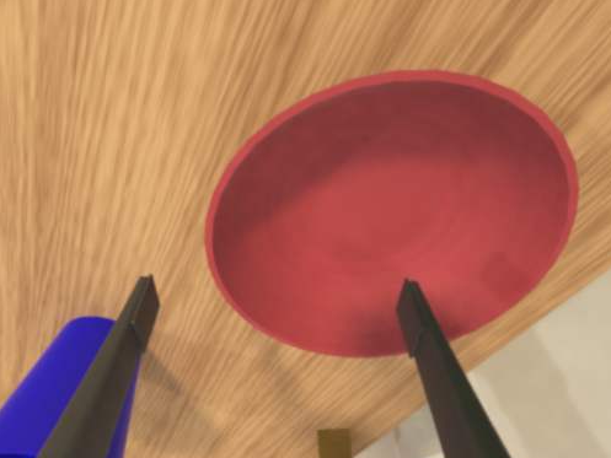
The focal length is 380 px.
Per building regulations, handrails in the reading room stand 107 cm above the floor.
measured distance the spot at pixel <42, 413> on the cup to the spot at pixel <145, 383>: 11 cm.
